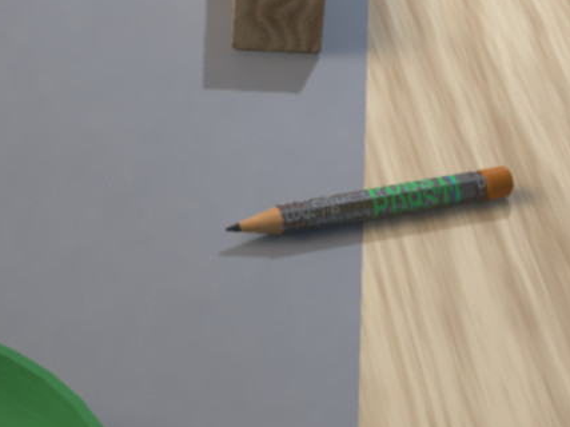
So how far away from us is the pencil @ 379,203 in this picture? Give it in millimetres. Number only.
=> 630
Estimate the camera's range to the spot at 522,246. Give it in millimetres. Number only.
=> 629
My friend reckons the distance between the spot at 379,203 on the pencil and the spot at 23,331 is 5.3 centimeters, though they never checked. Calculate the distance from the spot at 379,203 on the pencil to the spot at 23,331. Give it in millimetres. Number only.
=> 114
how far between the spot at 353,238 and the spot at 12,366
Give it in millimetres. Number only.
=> 145
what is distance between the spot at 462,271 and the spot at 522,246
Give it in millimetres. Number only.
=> 23
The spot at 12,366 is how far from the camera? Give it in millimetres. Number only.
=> 513
